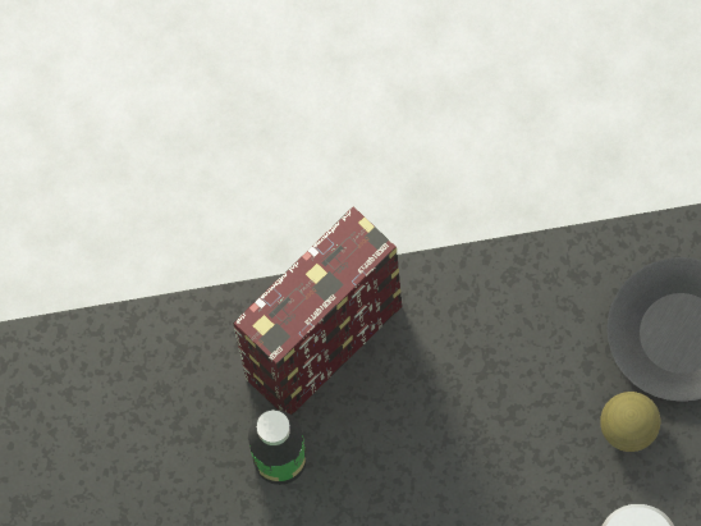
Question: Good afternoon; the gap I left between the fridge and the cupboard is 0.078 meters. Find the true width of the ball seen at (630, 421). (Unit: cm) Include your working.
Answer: Depth ≈ 424.0 cm
Edges: (600, 421), (659, 421)
Size in the image = 659 − 600 = 59 px
Focal length ≈ 4520 px
Real size = depth × size in the image ÷ focal length = 424.0 × 59 ÷ 4520 = 5.5 cm
